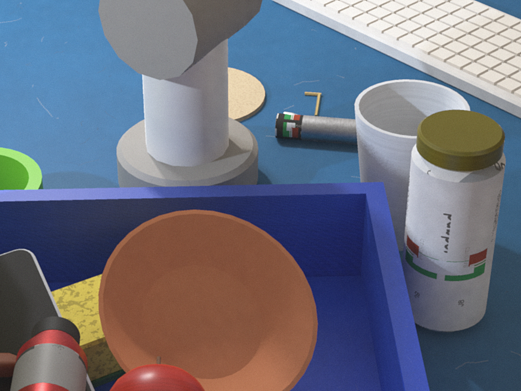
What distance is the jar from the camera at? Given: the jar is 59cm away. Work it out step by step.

Distance ≈ 59.0 cm (given)
There's nothing to calculate: the depth is 59.0 cm.
